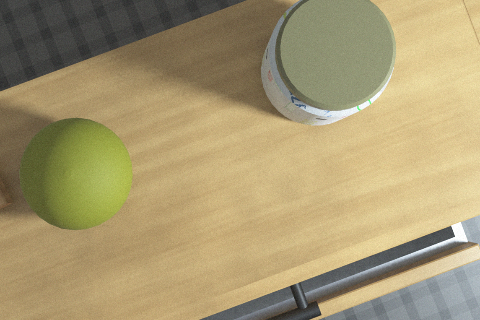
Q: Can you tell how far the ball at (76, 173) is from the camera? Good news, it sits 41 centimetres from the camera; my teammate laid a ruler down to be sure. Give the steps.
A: Distance from the camera ~ 41.0 cm (as stated)
So the depth is 41.0 cm.
